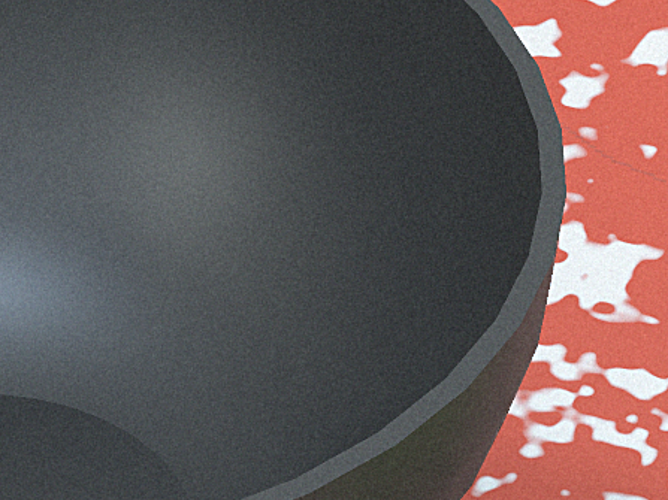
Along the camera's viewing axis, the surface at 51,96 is 28.9 in out.
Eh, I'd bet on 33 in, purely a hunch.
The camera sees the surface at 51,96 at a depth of 28.9 in.
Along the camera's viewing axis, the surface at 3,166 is 28.9 in out.
